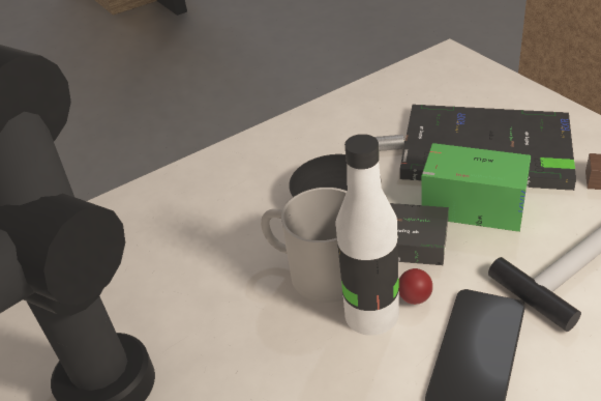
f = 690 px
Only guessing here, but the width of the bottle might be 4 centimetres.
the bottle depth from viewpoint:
66 centimetres.
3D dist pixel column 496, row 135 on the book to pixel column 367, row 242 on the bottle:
40 centimetres.
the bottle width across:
6 centimetres.
